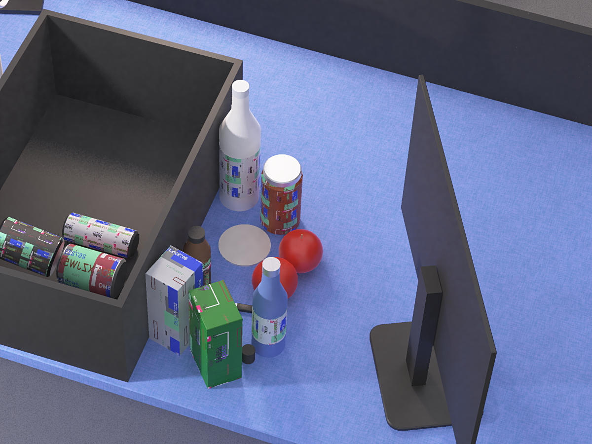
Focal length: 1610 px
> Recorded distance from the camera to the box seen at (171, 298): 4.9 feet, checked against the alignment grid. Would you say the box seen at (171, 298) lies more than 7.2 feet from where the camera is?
no
